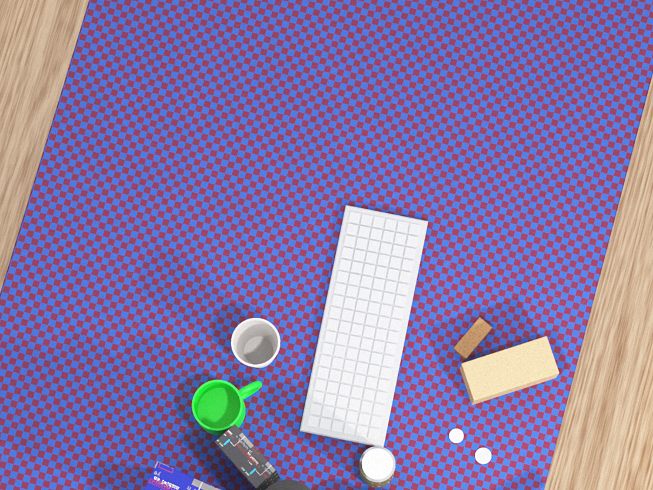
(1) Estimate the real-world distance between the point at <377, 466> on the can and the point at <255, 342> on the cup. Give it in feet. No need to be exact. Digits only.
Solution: 1
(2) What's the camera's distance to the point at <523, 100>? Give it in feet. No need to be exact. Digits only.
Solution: 12
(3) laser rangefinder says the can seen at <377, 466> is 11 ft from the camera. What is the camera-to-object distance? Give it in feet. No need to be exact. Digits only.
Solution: 11
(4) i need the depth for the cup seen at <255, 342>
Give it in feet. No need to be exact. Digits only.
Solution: 12
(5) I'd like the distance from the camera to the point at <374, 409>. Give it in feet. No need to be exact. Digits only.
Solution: 11
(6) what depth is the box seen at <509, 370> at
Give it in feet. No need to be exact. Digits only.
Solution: 11
